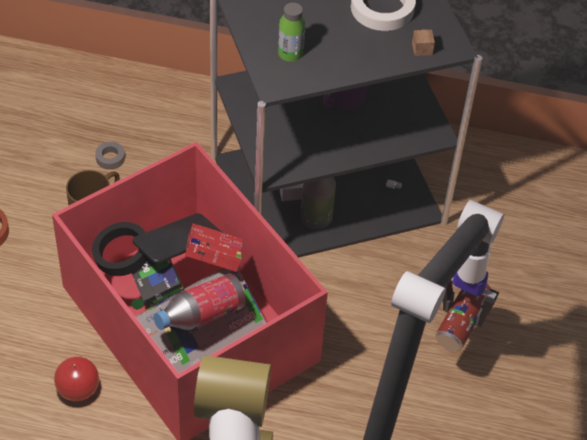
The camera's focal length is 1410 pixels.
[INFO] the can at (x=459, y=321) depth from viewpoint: 2.44 m
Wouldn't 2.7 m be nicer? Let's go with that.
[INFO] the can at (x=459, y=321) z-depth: 2.44 m
